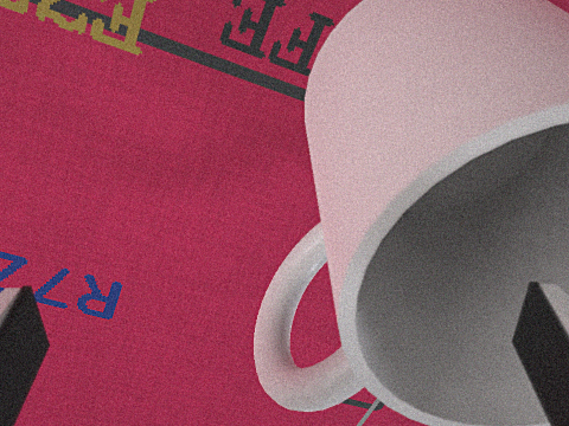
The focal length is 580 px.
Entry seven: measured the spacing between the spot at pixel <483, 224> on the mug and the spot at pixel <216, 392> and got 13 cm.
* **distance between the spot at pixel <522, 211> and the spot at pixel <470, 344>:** 5.1 cm
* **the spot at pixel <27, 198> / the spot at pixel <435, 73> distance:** 13.6 cm
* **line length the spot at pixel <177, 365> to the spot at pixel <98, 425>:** 5.2 cm
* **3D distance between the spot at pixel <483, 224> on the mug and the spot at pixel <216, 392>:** 13 cm
